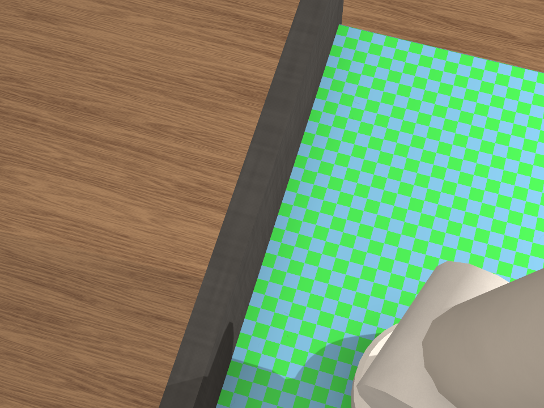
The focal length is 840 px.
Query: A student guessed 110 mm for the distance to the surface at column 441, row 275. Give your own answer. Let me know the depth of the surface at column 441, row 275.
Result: approx. 485 mm
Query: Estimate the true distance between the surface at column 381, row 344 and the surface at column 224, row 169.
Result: approx. 1141 mm
